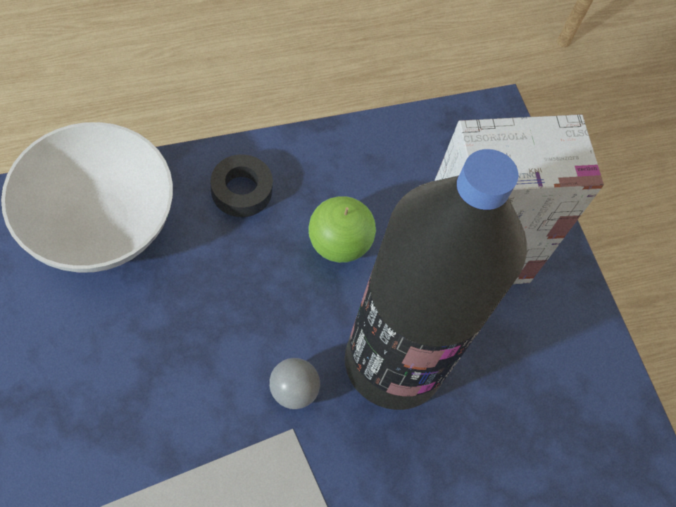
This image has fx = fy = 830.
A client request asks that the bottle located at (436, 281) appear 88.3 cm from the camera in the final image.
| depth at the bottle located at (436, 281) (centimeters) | 50.4 |
